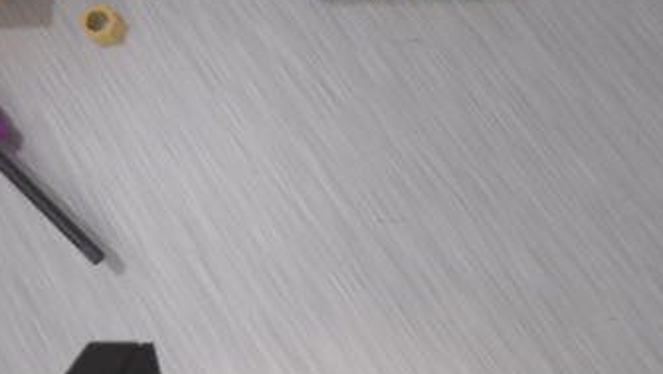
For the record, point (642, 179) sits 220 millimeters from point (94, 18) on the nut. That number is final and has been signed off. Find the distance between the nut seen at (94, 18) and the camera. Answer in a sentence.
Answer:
The camera depth at the nut seen at (94, 18) is 290 millimeters.
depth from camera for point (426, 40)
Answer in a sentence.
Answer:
The camera is separated from point (426, 40) by 272 millimeters.
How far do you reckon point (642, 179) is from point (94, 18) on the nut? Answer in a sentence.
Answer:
Point (94, 18) on the nut and point (642, 179) are 220 millimeters apart.
